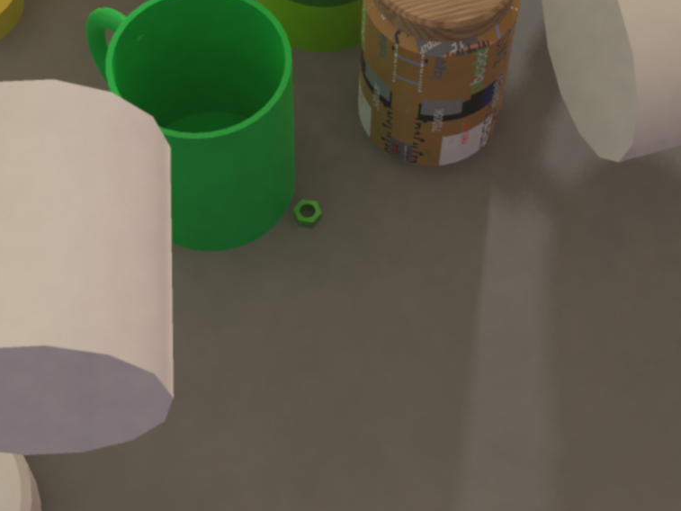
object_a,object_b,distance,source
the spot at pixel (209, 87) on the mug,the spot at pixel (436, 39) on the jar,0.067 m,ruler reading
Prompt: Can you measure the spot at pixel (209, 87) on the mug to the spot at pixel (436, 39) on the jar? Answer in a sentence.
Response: It's 0.067 m.

